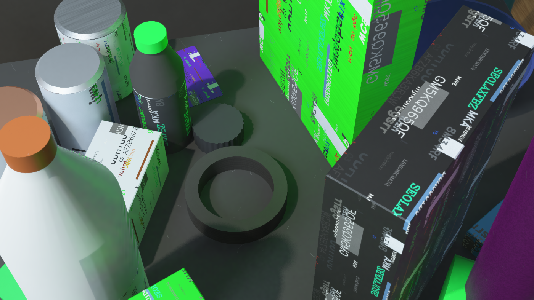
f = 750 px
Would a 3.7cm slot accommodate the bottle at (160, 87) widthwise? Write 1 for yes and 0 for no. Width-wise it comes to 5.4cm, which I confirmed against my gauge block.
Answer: 0
